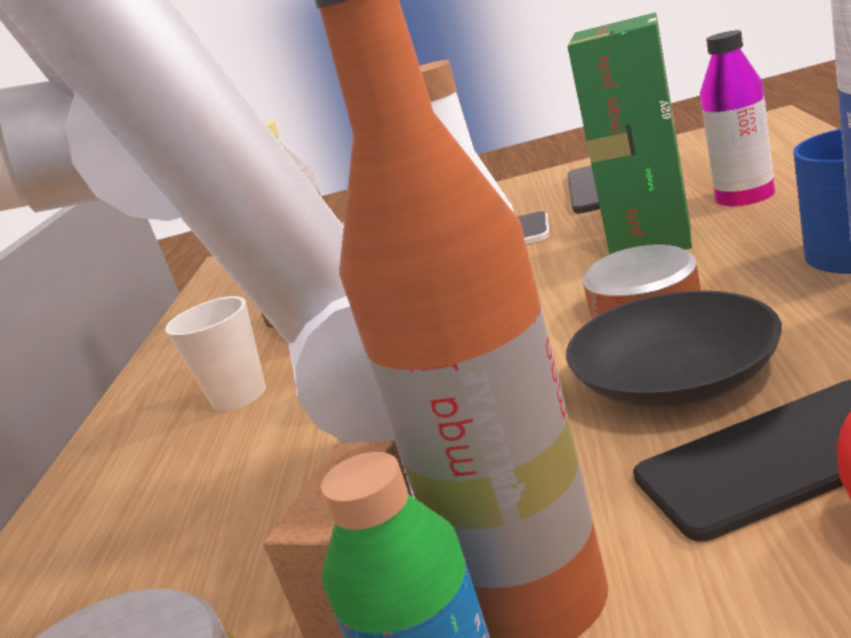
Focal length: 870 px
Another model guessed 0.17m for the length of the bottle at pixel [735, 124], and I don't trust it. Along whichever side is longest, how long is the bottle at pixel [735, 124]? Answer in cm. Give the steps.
Depth ≈ 77.5 cm
Edge pixels: (724, 32), (745, 205)
Apparent span = √((745 − 724)² + (205 − 32)²) = 174 px
Real span = depth × apparent span ÷ focal length = 77.5 × 174 ÷ 870 = 15.5 cm
